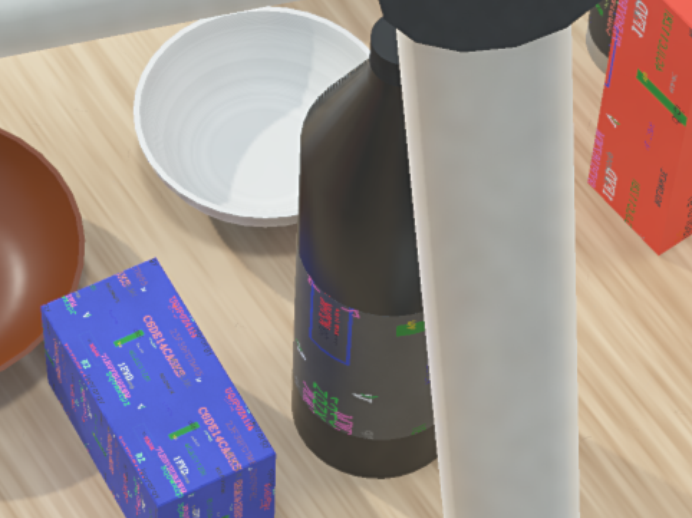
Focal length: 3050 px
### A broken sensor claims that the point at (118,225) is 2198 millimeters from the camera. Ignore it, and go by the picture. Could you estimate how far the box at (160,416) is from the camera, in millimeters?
1485

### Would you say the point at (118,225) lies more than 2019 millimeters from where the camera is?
No

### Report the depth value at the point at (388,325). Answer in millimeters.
1432

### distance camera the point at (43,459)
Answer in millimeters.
1555

